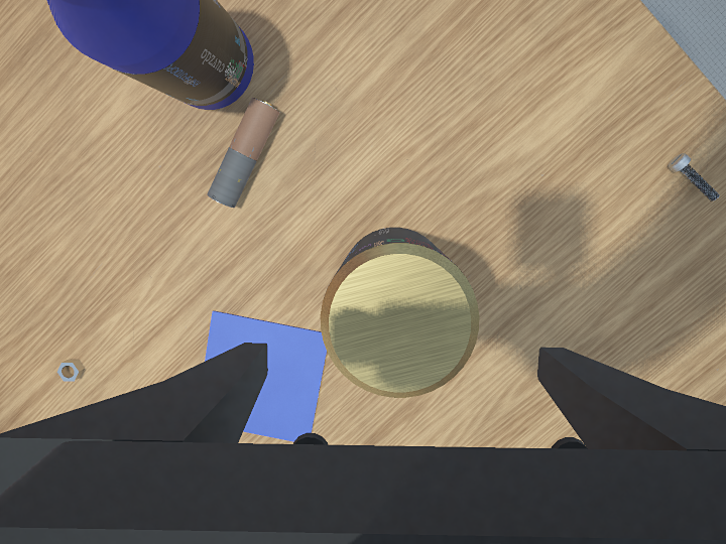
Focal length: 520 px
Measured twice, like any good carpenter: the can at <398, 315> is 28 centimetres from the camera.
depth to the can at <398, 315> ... 28 centimetres
